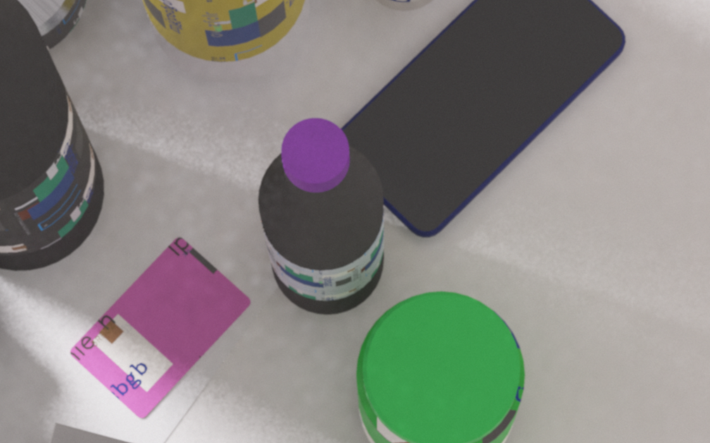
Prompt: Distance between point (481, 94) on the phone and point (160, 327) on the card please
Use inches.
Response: 8.4 in.

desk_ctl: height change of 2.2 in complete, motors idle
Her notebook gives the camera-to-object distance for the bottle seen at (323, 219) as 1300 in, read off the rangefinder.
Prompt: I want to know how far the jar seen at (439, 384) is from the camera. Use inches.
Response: 46.6 in.

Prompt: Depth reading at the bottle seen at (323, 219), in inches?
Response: 1300 in can't be right. It looks like about 44.9 in.

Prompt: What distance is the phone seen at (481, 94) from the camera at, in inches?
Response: 52.1 in.

